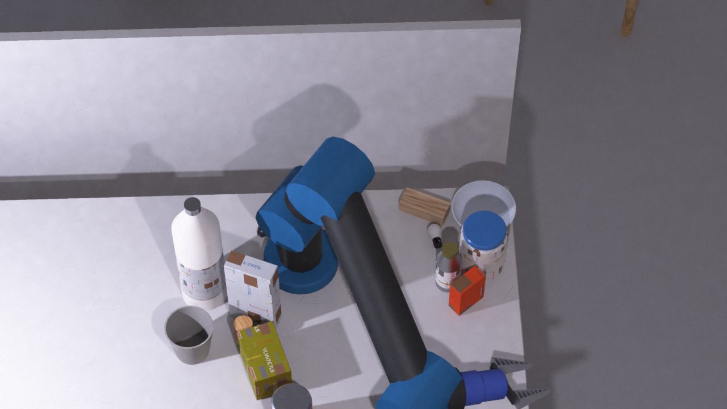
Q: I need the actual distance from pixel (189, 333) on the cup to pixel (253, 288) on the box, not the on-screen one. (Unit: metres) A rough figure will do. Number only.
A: 0.2
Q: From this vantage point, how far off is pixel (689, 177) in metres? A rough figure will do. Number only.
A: 4.7
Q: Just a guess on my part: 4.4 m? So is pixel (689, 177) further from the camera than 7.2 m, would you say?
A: nope
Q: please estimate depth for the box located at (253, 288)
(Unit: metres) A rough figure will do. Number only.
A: 3.4
